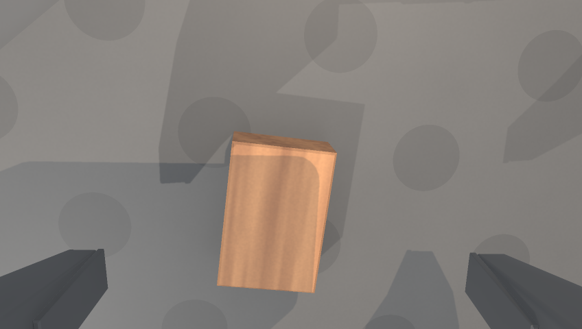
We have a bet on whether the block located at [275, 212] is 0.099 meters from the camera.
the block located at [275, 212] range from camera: 0.122 meters
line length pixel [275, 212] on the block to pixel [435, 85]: 0.059 meters
